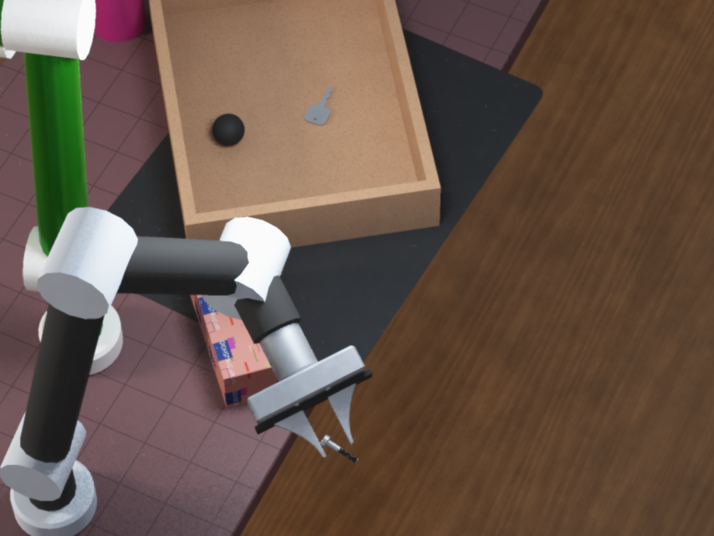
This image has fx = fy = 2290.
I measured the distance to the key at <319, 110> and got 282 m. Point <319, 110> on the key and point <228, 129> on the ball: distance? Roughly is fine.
13 cm
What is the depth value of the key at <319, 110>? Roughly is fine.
About 282 cm, going by the photo. Is 282 m a typo?
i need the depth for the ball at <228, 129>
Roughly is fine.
277 cm
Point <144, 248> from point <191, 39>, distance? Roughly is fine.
82 cm
